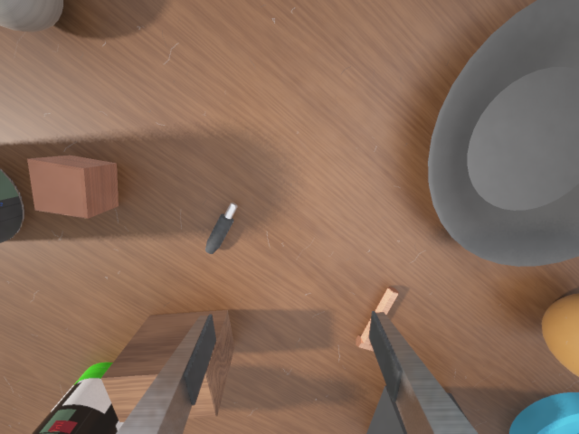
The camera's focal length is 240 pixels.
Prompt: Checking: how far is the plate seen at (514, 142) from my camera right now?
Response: 15.4 cm

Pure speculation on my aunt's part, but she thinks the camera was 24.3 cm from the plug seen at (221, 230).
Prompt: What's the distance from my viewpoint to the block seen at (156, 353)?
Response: 16.1 cm

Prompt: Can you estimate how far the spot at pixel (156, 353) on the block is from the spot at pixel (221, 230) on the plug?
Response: 9.1 cm

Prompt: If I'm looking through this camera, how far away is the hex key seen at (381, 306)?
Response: 18.9 cm

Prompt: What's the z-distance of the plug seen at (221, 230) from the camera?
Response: 16.5 cm

